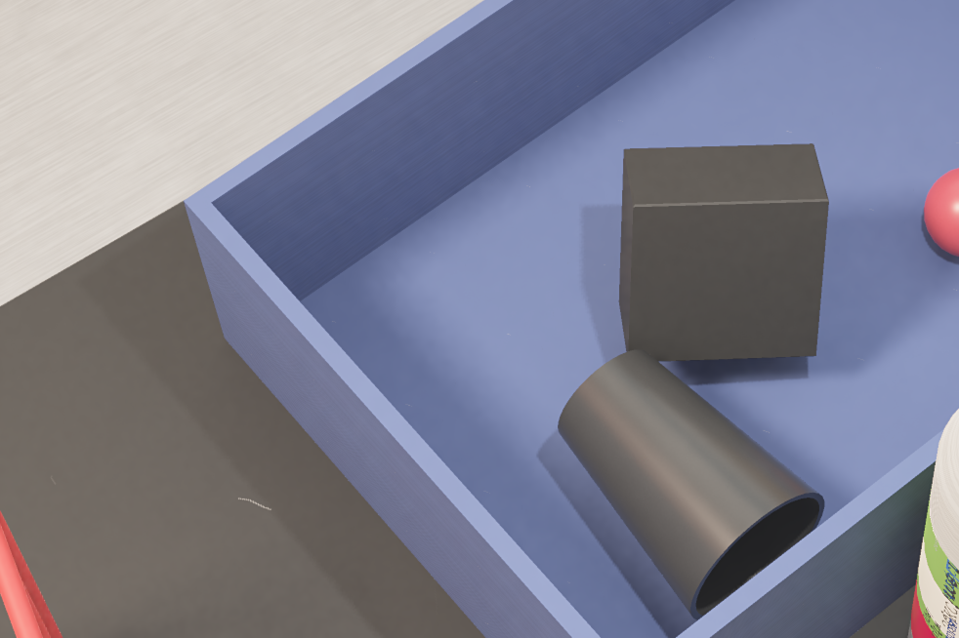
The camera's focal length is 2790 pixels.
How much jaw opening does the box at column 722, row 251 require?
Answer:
Roughly 8.9 cm.
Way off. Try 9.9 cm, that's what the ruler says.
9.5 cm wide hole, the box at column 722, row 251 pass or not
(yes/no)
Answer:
No.
